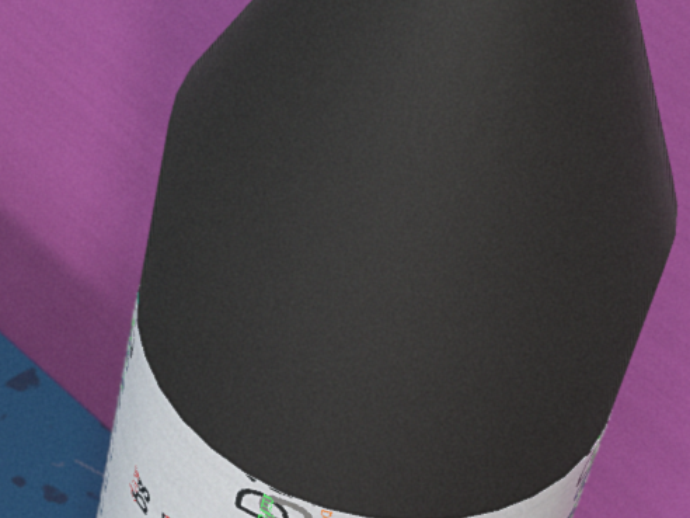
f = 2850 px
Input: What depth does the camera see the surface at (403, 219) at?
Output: 38.3 centimeters.
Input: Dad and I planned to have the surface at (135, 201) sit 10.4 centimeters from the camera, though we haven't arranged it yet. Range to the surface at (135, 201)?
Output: 69 centimeters.
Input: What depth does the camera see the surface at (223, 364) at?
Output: 40.7 centimeters.
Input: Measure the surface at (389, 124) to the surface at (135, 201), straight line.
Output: 31.6 centimeters.
